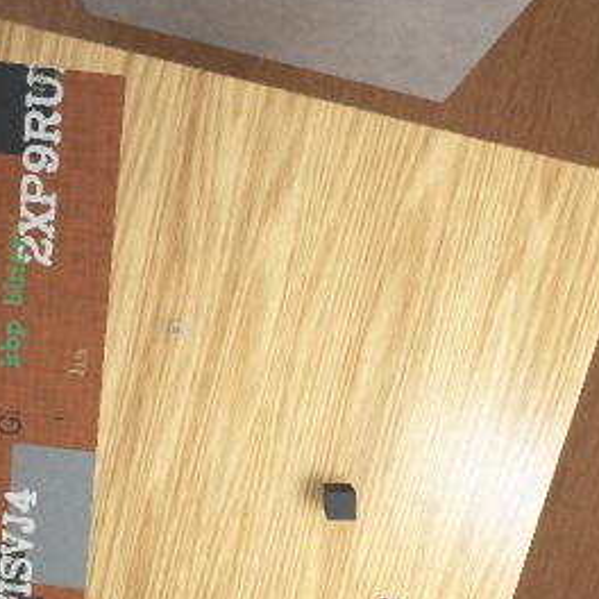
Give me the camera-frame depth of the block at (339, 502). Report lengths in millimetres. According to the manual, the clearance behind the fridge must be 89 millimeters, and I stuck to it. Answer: About 342 millimeters.
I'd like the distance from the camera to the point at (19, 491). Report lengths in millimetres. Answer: About 338 millimeters.
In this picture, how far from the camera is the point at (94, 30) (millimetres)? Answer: About 1017 millimeters.
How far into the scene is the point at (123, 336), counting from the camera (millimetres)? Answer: About 353 millimeters.
